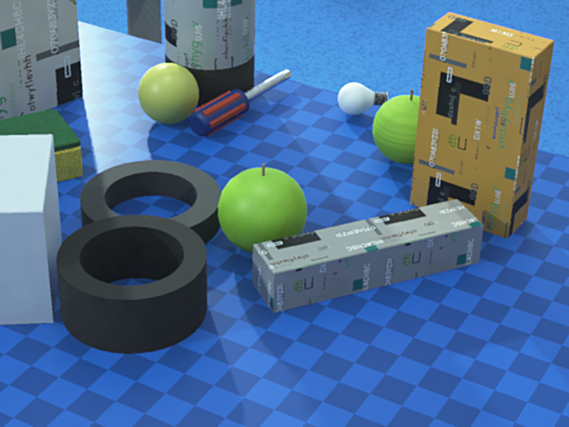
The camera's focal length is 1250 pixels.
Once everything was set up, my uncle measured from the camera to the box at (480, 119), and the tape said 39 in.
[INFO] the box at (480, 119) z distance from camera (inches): 39
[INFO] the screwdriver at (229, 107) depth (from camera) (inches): 46
